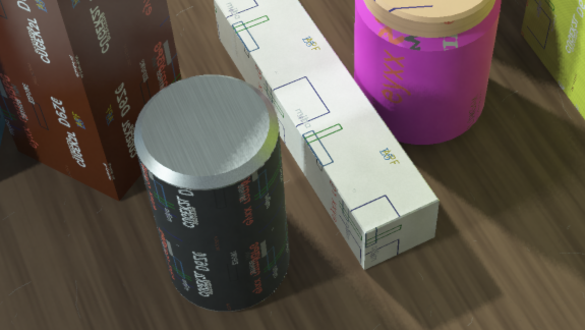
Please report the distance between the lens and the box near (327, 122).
It's about 23.3 in away.
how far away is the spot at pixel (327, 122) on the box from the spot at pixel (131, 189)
The distance is about 4.7 in.
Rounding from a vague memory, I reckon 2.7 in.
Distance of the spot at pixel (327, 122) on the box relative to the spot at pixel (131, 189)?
Approximately 4.7 in.
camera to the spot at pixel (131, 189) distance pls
Approximately 24.3 in.
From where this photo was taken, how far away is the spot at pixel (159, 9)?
Approximately 22.2 in.
